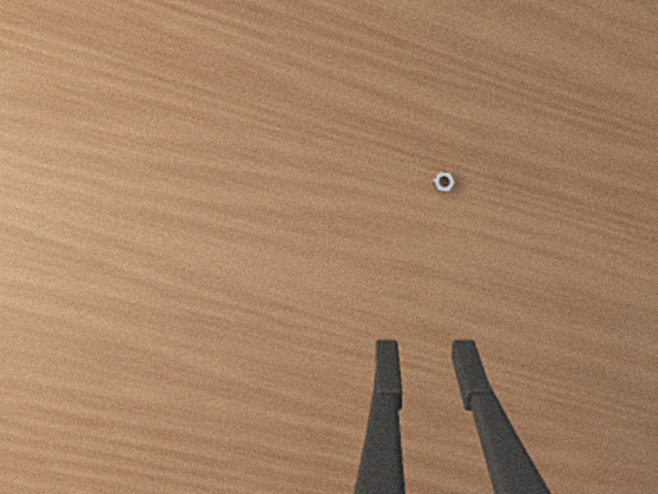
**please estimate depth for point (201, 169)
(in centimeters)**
22.9 cm.

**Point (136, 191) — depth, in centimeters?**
22.6 cm.

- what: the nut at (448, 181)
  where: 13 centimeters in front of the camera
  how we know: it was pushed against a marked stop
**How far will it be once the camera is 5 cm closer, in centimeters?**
8 cm.

